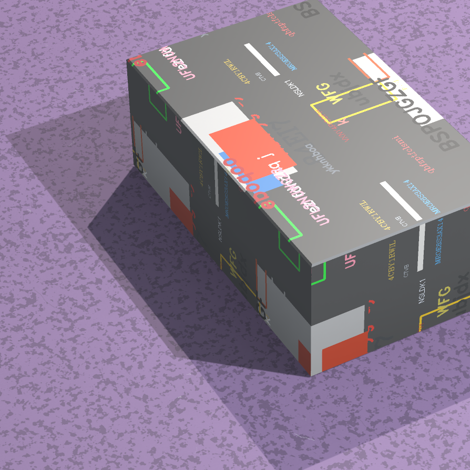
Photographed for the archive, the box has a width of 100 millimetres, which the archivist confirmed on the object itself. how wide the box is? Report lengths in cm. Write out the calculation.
Physical size ≈ 10.0 cm (from the question)
There's nothing to calculate: the width is 10.0 cm.
